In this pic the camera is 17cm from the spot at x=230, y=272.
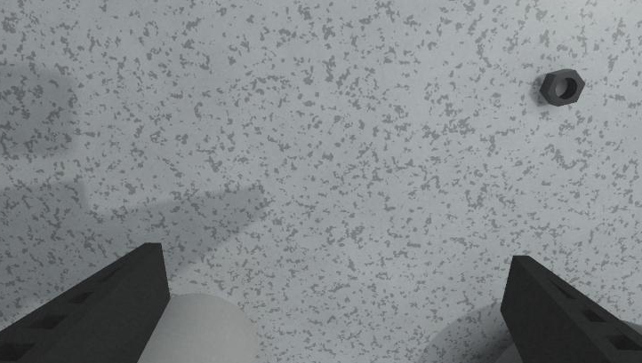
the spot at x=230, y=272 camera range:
17cm
